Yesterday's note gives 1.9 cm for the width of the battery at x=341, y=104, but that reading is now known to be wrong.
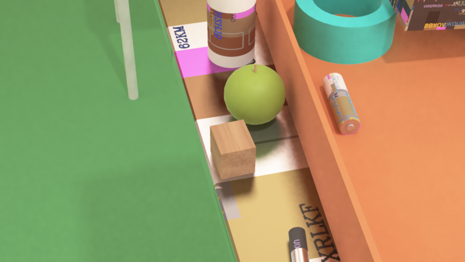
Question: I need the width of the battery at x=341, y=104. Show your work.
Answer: Depth ≈ 74.0 cm
Opposite edges: (331, 107), (351, 100)
Size in the image = √((351 − 331)² + (107 − 100)²) = 21 px
Focal length ≈ 760 px
Physical size = depth × size in the image / focal length = 74.0 × 21 / 760 = 2.0 cm
